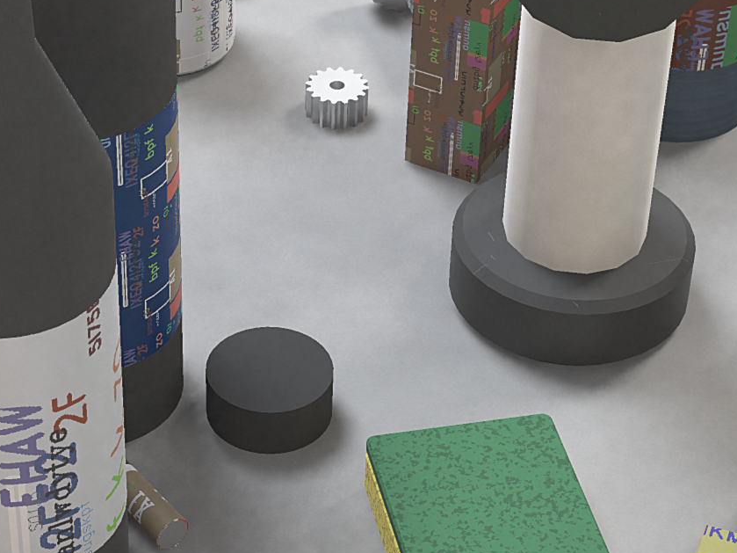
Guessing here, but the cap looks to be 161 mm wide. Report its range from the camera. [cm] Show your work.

True span ~ 4.9 cm
Endpoints: (205, 390), (332, 390)
Apparent span = 332 - 205 = 127 px
Focal length ~ 2350 px
Depth = focal length * true span / apparent span = 2350 * 4.9 / 127 = 90.7 cm
